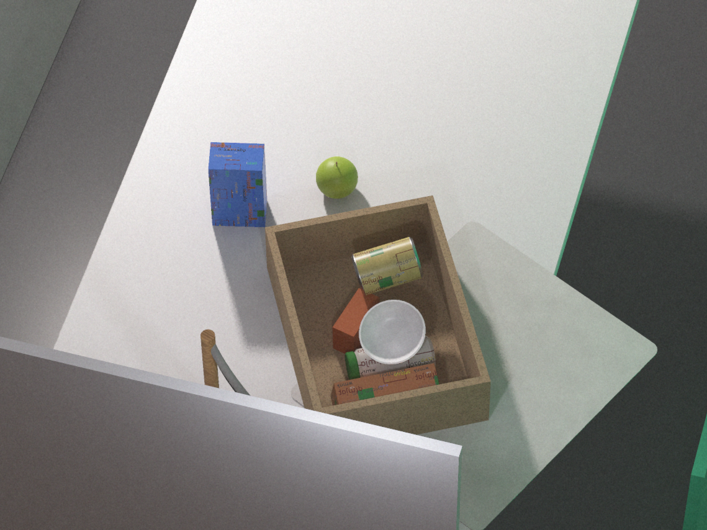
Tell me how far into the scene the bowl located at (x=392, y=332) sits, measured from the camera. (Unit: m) It's roughly 5.23 metres from the lens.
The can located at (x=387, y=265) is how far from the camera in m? The depth is 5.23 metres.
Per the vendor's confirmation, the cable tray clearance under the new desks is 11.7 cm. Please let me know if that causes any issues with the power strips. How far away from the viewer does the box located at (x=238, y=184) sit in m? 5.36 metres.
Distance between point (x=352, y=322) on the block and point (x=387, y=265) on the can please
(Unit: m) About 0.12 metres apart.
